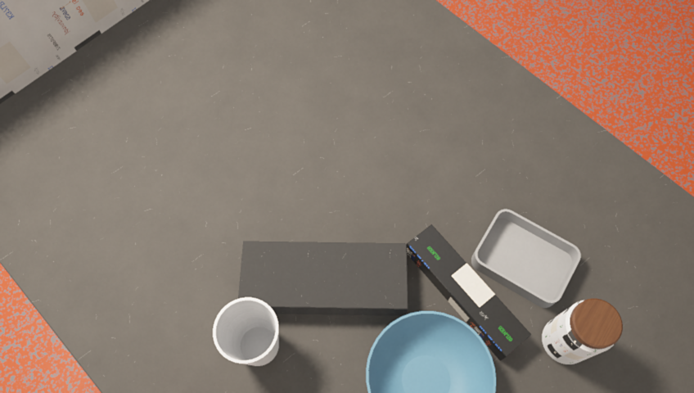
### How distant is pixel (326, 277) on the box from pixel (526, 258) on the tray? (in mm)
287 mm

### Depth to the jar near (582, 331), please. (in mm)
707 mm

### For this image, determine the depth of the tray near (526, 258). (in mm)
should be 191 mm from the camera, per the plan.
868 mm

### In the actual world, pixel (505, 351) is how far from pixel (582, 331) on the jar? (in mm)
112 mm

